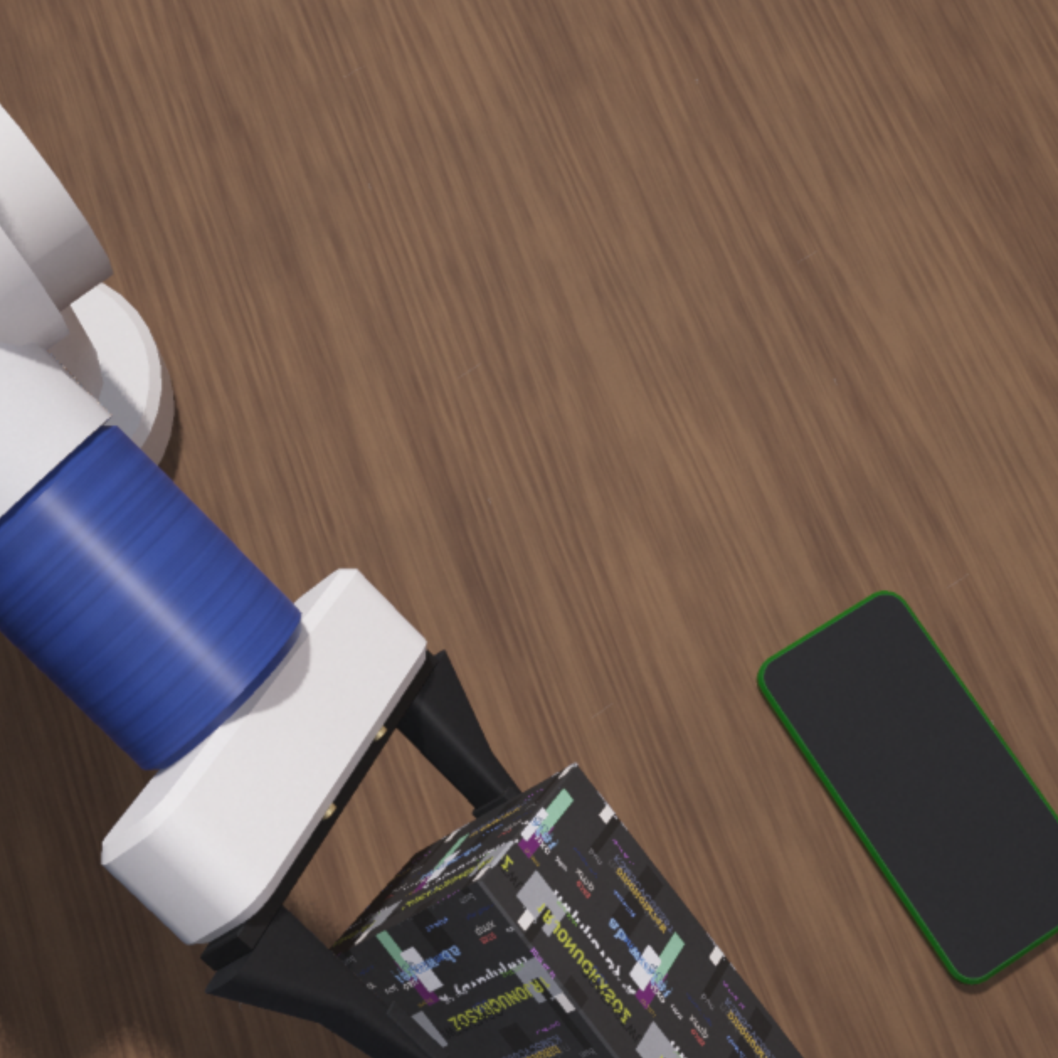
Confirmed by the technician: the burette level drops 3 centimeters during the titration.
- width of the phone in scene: 7 centimeters
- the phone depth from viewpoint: 65 centimeters
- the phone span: 14 centimeters
